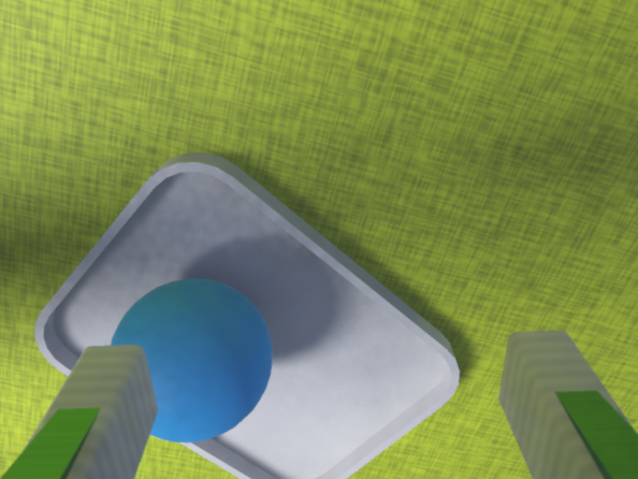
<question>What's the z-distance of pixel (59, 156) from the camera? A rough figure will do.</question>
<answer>roughly 20 cm</answer>
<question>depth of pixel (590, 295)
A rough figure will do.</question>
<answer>roughly 22 cm</answer>
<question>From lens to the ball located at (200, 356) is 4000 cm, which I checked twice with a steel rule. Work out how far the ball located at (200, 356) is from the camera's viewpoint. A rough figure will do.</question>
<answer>4000 cm can't be right. It looks like about 17 cm.</answer>
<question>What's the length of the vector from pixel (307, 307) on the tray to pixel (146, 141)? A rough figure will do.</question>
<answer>roughly 9 cm</answer>
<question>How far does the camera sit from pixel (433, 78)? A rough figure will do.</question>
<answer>roughly 18 cm</answer>
